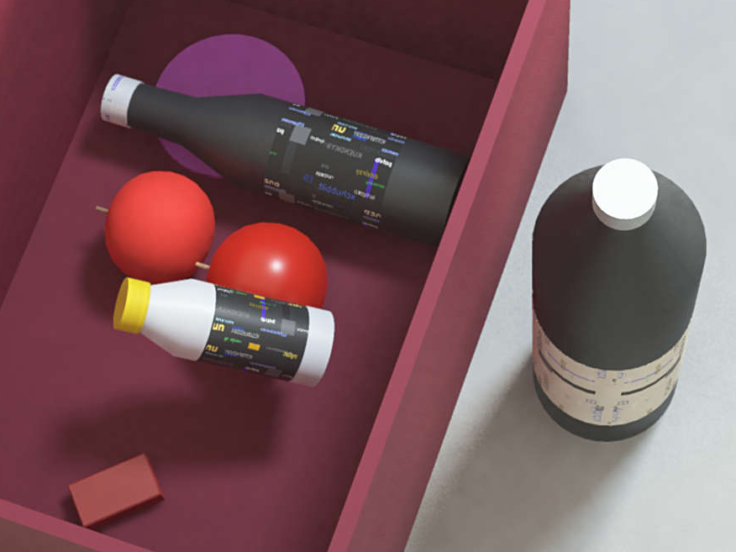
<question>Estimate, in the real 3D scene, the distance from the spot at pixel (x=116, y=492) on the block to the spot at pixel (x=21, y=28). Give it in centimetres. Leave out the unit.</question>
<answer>28.1</answer>
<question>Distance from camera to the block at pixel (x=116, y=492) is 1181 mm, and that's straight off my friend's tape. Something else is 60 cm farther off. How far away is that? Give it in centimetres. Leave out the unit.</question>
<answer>178.1</answer>
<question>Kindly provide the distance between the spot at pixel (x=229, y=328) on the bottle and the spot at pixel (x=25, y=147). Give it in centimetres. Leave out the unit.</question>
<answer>18.1</answer>
